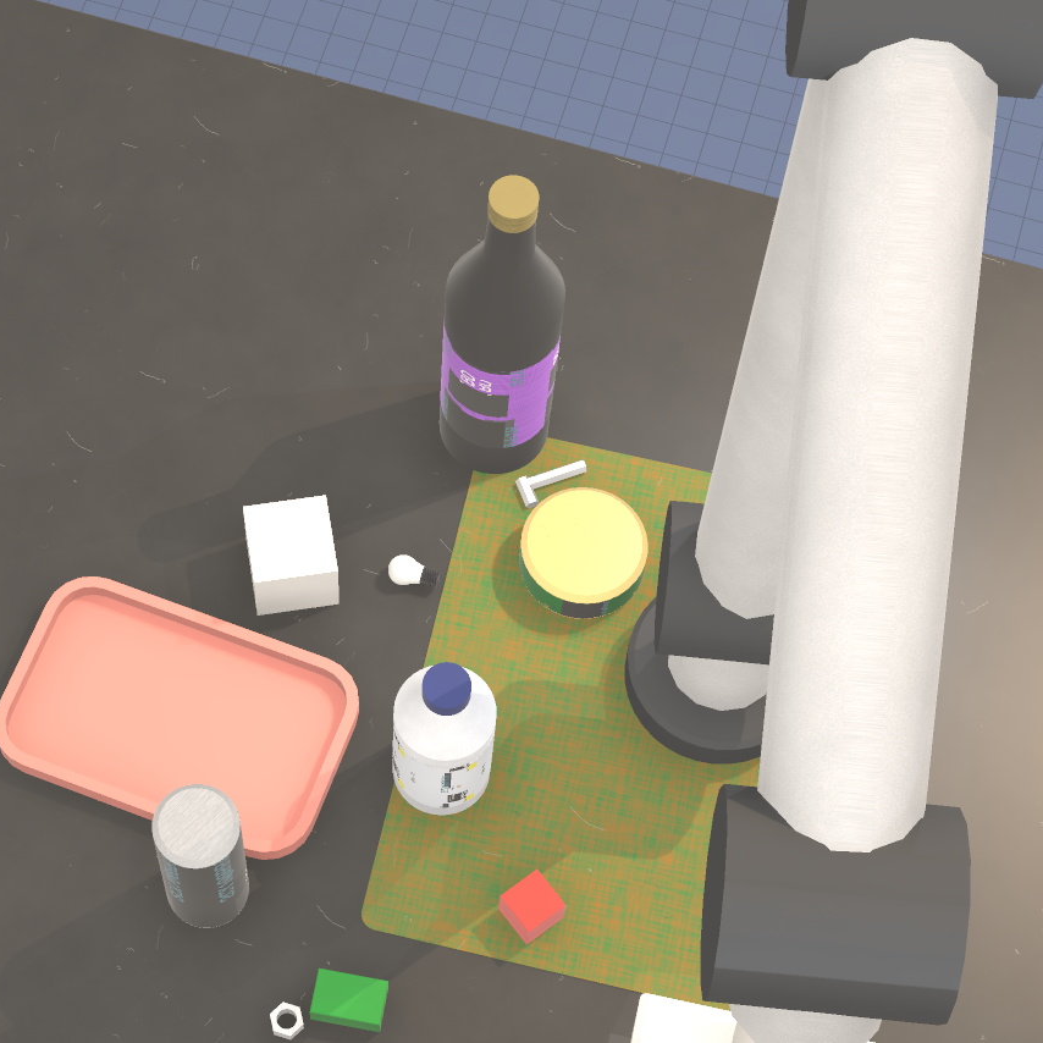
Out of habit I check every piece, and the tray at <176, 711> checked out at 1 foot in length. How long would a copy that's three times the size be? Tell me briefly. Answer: That would be 3 feet.
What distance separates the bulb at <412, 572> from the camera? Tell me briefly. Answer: It's 8.2 feet away.
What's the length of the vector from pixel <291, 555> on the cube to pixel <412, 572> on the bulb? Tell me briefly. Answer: Straight line: 0.4 feet.
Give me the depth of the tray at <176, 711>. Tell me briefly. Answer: Depth: 8.1 feet.
